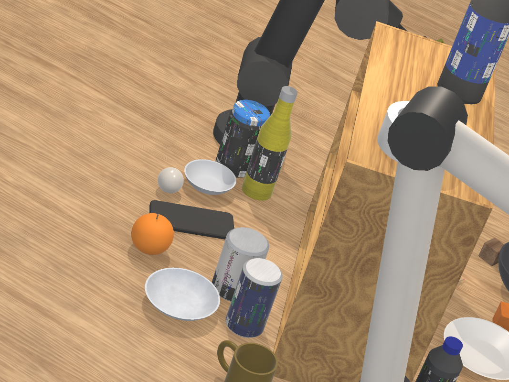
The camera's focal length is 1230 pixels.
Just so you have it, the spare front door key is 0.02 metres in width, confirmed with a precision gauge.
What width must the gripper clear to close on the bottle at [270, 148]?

Width-wise, the bottle at [270, 148] comes in at 0.06 metres.

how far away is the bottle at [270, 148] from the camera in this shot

The camera is separated from the bottle at [270, 148] by 2.28 metres.

